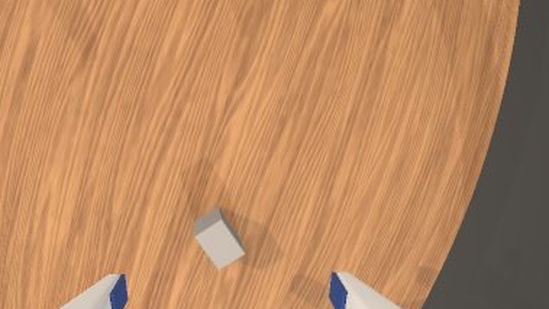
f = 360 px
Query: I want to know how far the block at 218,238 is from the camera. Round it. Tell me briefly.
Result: Approximately 0.23 metres.
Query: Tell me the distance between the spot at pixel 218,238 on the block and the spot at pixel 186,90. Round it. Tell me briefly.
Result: Around 0.11 metres, point to point.
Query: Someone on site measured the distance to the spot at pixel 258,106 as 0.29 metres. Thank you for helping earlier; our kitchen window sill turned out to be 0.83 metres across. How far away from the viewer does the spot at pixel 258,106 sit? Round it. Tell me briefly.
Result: 0.29 metres.
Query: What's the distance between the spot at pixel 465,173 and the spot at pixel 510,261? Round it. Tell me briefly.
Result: 1.28 metres
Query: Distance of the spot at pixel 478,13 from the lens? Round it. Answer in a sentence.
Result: That's 0.33 metres.
